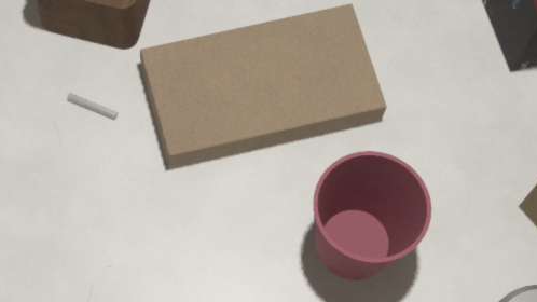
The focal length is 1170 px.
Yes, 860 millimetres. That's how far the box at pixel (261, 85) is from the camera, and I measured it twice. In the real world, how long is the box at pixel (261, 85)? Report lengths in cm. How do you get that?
Distance from the camera = 86.0 cm (your figure)
Edges: (153, 109), (370, 59)
Size in the image = √((370 - 153)² + (109 - 59)²) = 223 px
Physical size = distance from the camera · size in the image / focal length = 86.0 · 223 / 1170 = 16.4 cm
